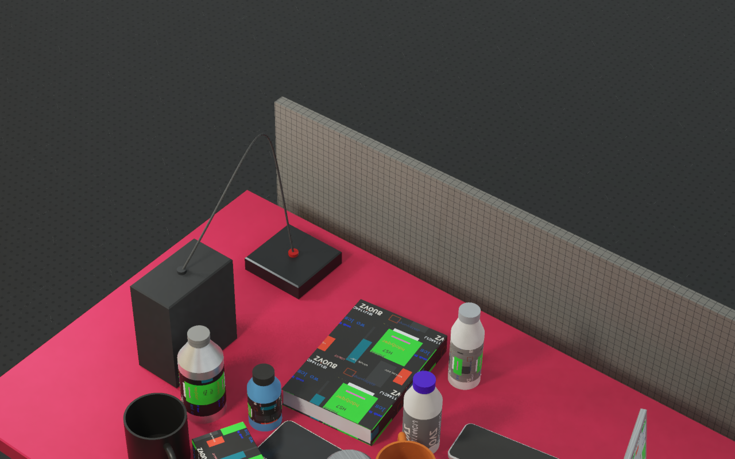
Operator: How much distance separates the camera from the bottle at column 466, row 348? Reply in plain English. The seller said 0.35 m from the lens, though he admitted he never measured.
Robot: The bottle at column 466, row 348 has a depth from the camera of 2.09 m.
